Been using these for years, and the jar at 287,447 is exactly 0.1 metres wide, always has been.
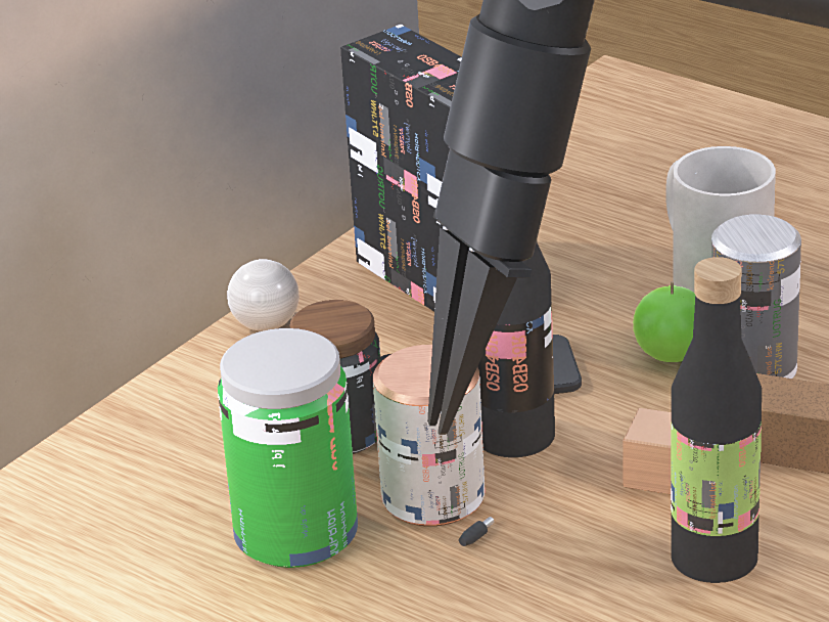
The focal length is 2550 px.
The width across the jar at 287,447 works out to 0.1 metres.
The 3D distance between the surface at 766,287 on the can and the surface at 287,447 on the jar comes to 0.46 metres.
